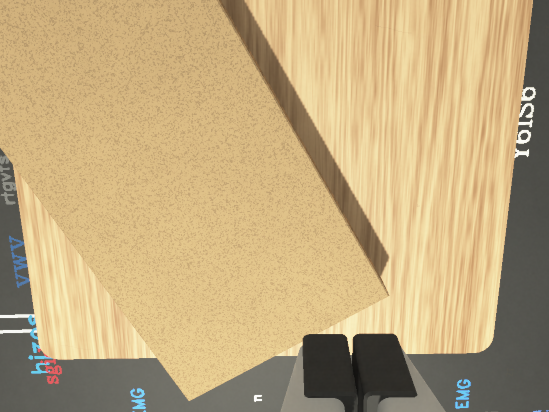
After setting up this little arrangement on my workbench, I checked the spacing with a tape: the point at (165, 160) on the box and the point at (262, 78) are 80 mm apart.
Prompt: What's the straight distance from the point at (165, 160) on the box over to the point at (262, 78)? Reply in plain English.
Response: The straight-line distance between the point at (165, 160) on the box and the point at (262, 78) is 80 mm.

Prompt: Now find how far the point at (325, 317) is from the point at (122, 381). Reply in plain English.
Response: Between the point at (122, 381) and the point at (325, 317), the distance is 175 mm.

